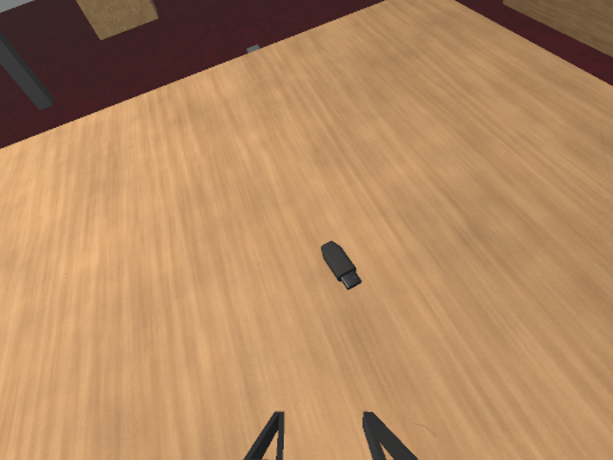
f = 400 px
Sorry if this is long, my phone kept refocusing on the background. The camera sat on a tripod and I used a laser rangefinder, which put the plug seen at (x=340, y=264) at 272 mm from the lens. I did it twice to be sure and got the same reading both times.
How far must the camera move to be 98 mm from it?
174 mm
